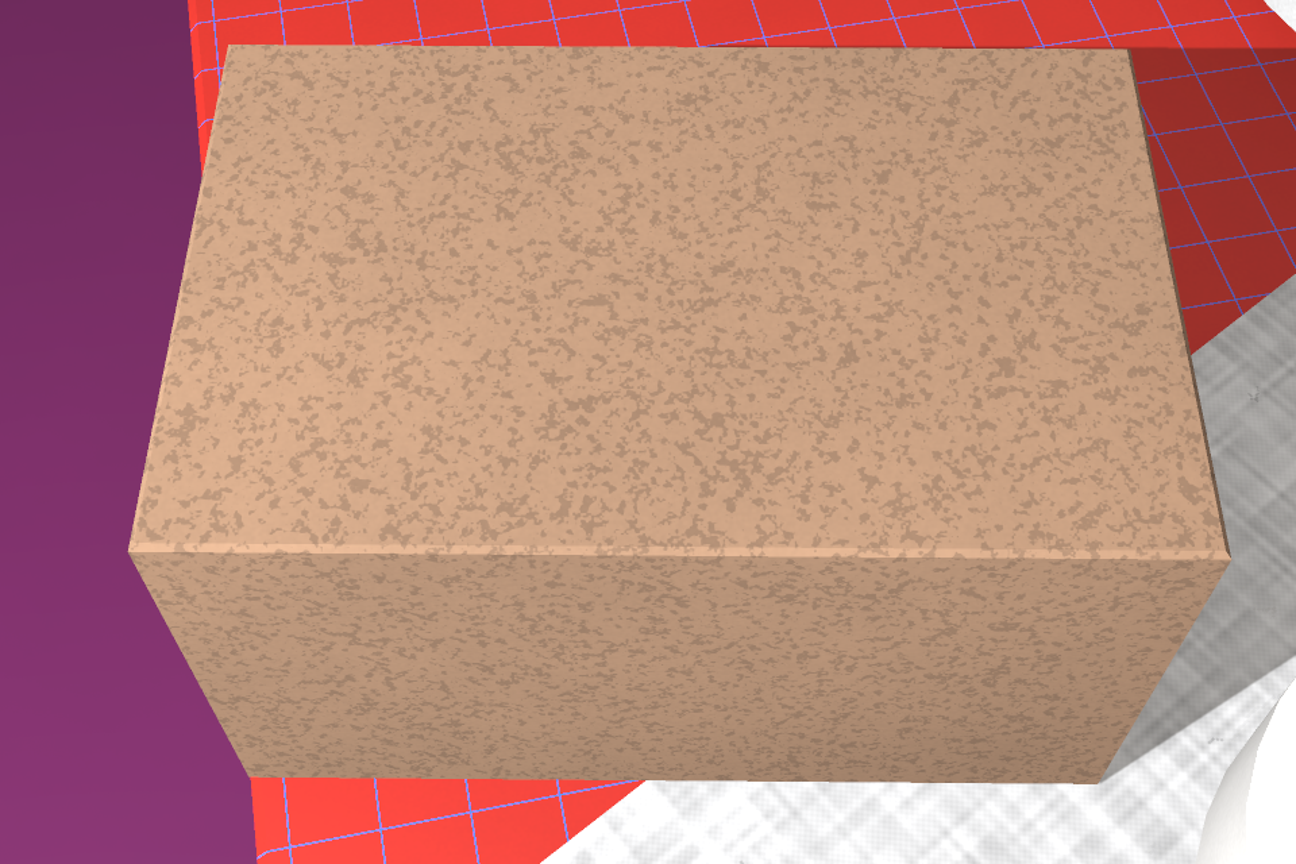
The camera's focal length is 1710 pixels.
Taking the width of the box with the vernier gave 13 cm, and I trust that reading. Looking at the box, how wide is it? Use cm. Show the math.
True size = 13.0 cm (as stated)
Answer: 13.0 cm
